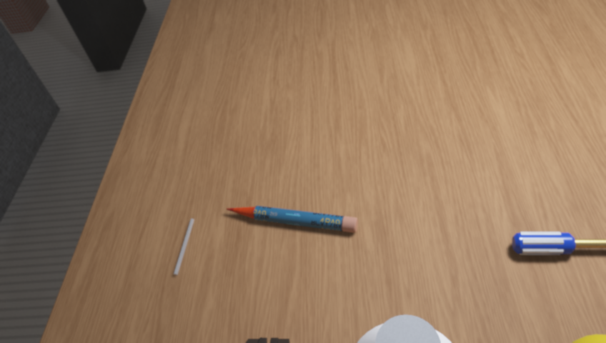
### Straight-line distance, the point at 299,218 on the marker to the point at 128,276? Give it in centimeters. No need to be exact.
about 17 cm

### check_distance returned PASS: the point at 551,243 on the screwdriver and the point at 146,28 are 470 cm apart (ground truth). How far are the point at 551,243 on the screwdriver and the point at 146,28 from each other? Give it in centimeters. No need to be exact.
470 cm

